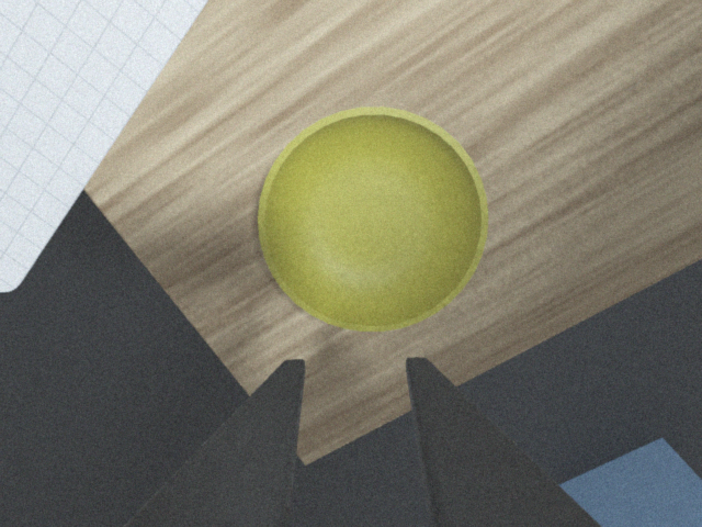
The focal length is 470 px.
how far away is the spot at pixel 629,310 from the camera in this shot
1199mm.
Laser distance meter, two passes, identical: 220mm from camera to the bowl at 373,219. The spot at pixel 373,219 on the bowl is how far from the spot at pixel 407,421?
1174mm.
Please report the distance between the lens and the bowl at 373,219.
220mm.
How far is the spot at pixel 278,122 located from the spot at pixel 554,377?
1234mm.
